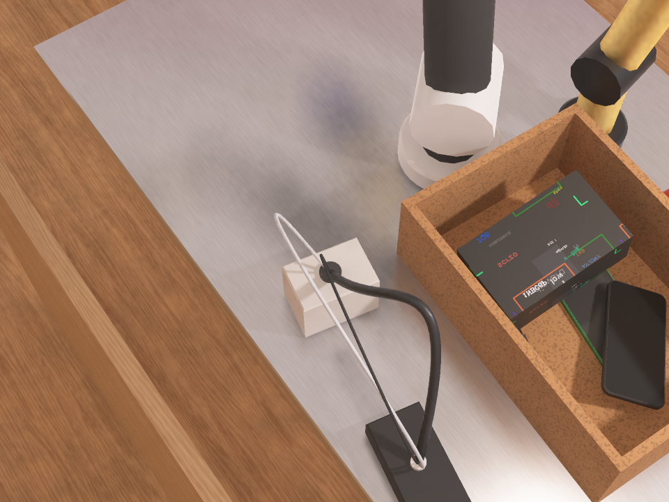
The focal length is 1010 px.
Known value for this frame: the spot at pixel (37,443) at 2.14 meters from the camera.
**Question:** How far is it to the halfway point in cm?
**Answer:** 107 cm.

